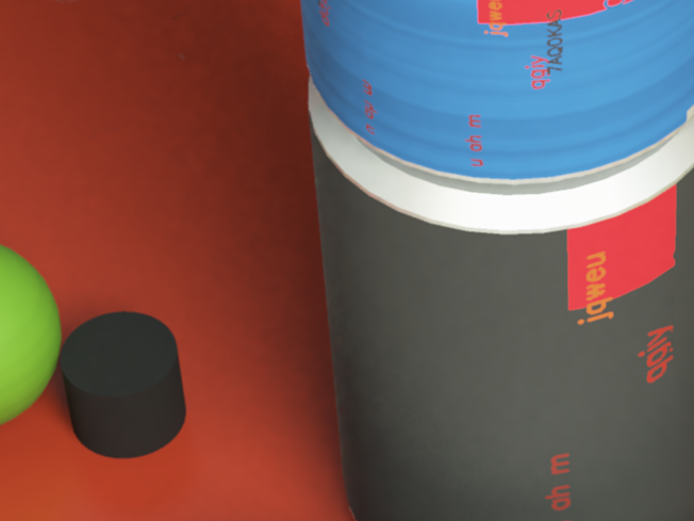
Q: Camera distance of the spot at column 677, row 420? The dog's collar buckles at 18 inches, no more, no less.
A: 22.3 inches.
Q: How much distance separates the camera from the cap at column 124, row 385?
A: 24.3 inches.
